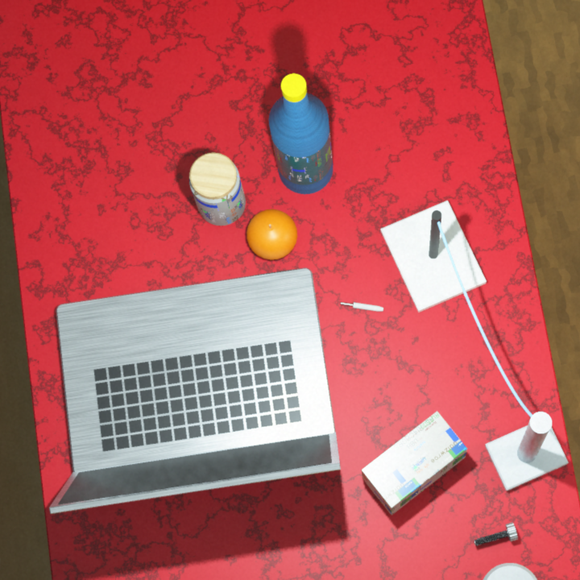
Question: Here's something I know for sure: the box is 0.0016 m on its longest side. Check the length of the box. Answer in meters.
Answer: I think there's been a mix-up: it looks like 0.13 m, not 0.0016 m.

